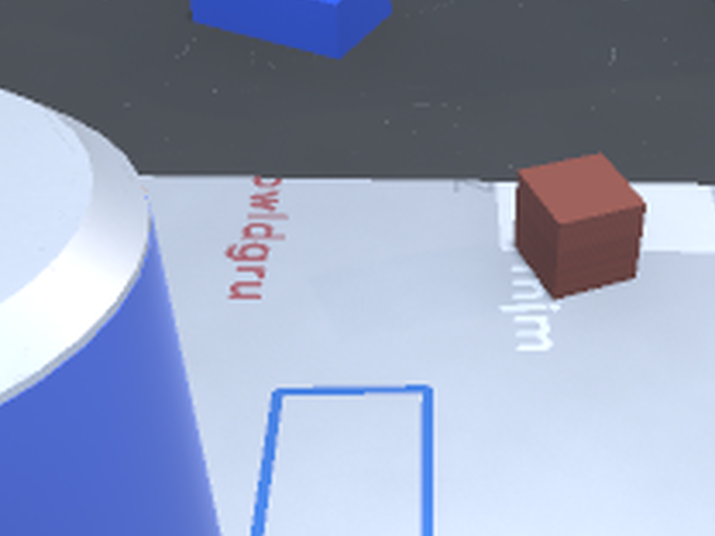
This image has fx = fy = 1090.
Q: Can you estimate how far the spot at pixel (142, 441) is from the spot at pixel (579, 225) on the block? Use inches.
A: 7.4 inches
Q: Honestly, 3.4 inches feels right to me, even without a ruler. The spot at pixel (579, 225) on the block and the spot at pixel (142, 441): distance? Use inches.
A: 7.4 inches
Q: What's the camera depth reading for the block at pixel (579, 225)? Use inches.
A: 11 inches
